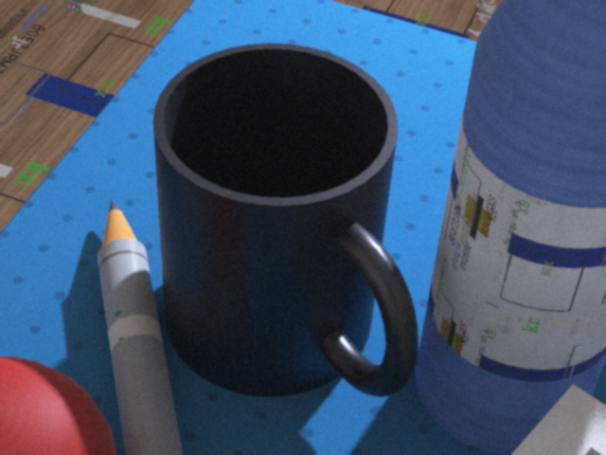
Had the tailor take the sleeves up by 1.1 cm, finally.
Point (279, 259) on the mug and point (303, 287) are 1.6 cm apart.
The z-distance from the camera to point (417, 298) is 43.5 cm.
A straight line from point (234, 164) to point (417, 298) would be 8.3 cm long.
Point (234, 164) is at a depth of 41.7 cm.
